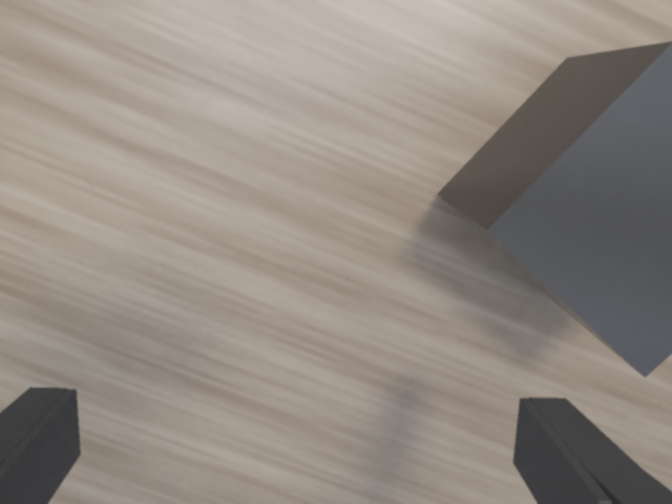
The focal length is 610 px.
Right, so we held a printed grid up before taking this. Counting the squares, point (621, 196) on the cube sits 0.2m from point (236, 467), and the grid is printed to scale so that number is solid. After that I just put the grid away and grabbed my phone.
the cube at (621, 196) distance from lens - 0.18m.
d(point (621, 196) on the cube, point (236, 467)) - 0.2m.
